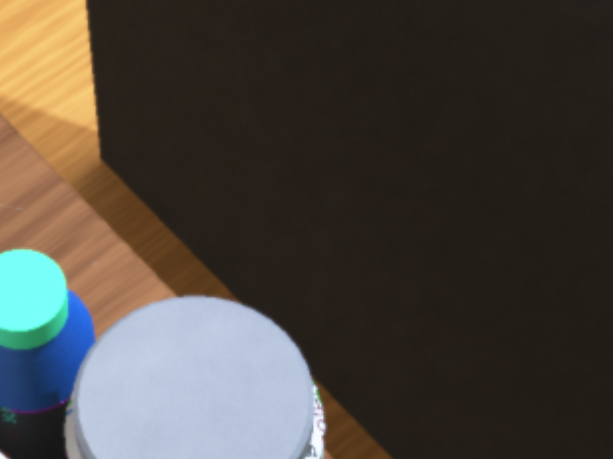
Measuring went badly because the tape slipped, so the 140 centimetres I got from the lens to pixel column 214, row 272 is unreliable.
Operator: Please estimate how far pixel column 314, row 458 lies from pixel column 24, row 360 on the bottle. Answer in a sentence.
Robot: The vector from pixel column 24, row 360 on the bottle to pixel column 314, row 458 has a length of 10 centimetres.
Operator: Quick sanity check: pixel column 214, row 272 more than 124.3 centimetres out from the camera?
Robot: Yes
